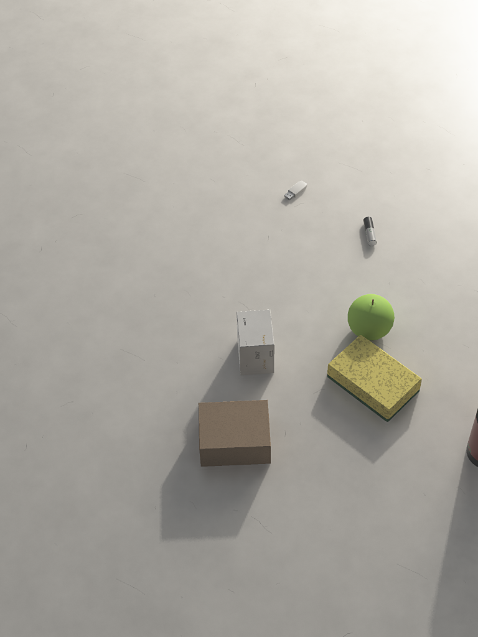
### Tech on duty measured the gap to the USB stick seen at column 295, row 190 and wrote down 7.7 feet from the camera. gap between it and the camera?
7.7 feet

